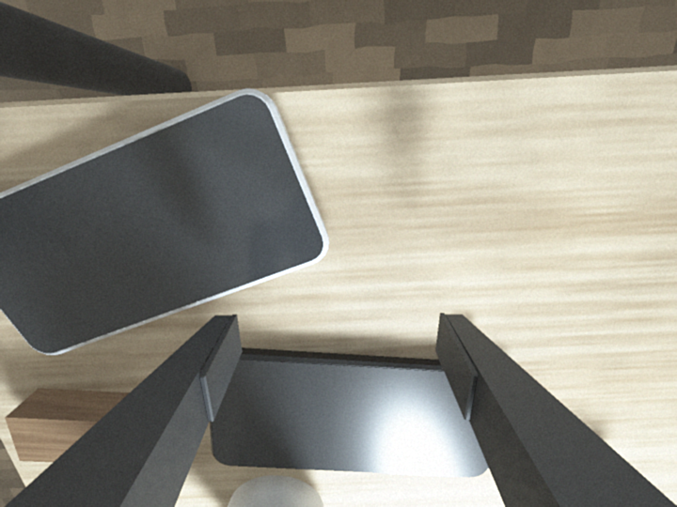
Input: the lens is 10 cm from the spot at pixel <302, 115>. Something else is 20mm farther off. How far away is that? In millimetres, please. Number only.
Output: 120
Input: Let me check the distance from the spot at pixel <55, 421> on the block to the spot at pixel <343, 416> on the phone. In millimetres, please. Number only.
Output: 102
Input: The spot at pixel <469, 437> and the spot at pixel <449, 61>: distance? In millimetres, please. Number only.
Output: 764
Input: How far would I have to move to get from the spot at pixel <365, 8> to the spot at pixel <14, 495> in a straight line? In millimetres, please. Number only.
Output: 1774
